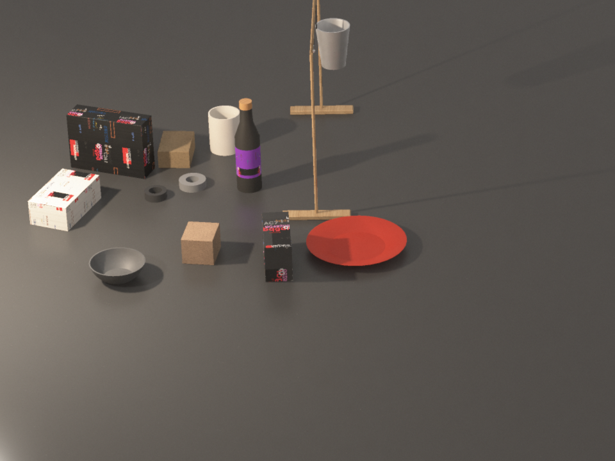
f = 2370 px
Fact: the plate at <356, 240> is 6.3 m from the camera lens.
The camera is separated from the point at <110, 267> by 6.2 m.
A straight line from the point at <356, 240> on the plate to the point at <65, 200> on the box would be 0.8 m long.
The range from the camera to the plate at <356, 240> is 6.3 m.
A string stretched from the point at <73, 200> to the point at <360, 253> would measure 0.8 m.
